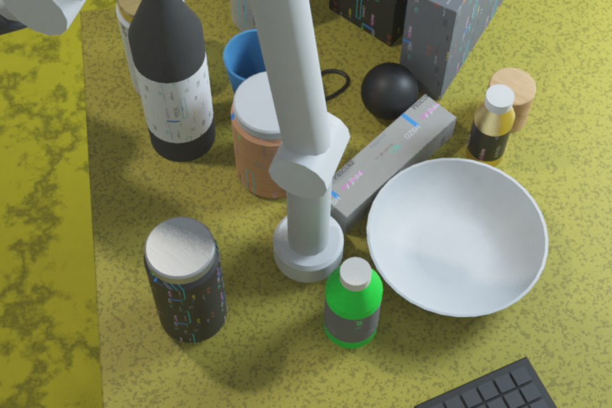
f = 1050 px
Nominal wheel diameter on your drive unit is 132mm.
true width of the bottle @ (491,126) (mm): 42
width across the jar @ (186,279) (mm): 70
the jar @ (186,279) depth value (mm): 965
